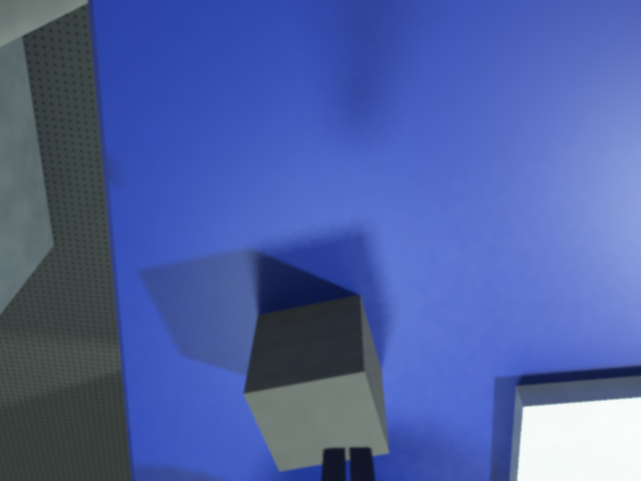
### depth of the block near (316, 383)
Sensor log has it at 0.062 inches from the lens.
I think there's been a mix-up: it looks like 6.2 inches, not 0.062 inches.

